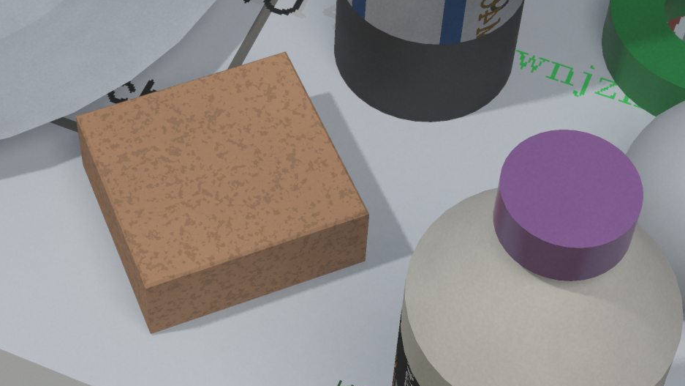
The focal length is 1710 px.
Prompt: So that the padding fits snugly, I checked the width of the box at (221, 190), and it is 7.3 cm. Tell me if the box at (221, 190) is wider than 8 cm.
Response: no

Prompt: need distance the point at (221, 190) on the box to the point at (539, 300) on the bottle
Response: ~15.7 cm

